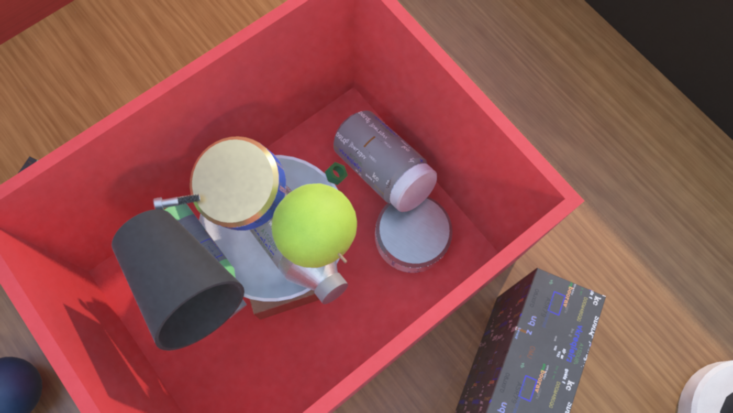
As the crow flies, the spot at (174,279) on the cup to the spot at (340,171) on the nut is 22.4 centimeters.
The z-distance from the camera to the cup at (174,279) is 47.7 centimeters.
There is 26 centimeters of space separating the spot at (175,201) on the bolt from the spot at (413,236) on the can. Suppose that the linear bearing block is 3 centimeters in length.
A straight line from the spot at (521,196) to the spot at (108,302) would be 45.9 centimeters long.
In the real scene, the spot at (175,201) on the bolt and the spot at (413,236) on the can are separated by 26 centimeters, point to point.
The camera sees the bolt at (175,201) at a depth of 55.8 centimeters.
